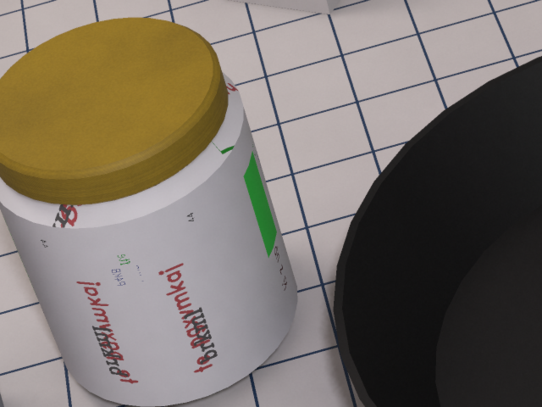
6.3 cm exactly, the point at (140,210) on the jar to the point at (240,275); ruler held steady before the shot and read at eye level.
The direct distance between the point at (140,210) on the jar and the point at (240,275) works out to 6.3 cm.
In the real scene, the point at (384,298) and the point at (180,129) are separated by 11.6 cm, point to point.
